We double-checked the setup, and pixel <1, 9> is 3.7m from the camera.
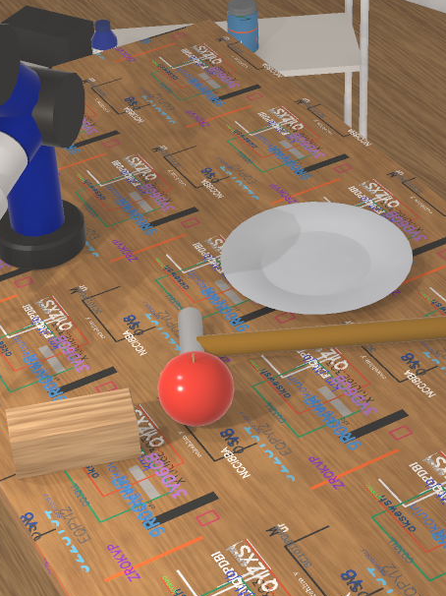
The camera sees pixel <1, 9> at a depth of 3.7m.
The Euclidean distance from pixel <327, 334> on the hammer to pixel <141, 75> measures 0.6m.
